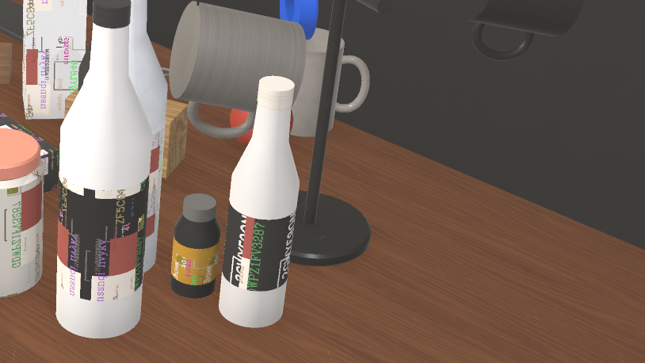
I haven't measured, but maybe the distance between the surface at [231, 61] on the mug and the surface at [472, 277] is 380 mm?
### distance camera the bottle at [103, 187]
It's roughly 962 mm from the lens.

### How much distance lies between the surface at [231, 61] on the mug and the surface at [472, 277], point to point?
339 mm

